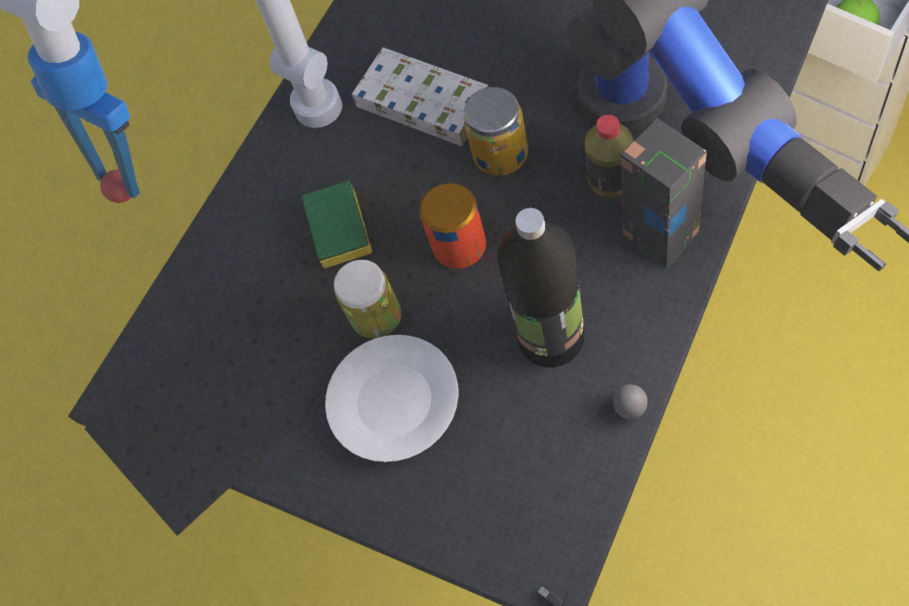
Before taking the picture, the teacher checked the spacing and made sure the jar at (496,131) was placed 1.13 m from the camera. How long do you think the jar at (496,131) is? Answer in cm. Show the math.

Depth: about 113.0 cm, as given
Endpoints: (485, 87), (507, 174)
Span in pixels = sqrt((507 - 485)^2 + (174 - 87)^2) = 90 px
Focal length: about 1100 px
True span = depth * span in pixels / focal length = 113.0 * 90 / 1100 = 9.2 cm
